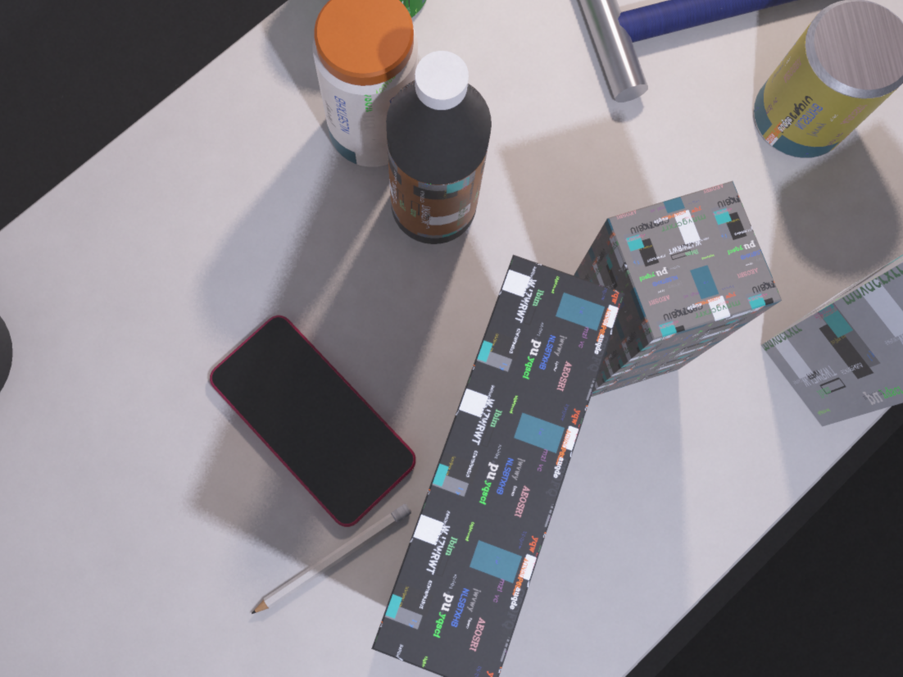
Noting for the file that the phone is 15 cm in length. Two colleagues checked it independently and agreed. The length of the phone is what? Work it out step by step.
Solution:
Real size ≈ 15.0 cm (your figure)
No estimate is needed, so the answer is 15.0 cm.
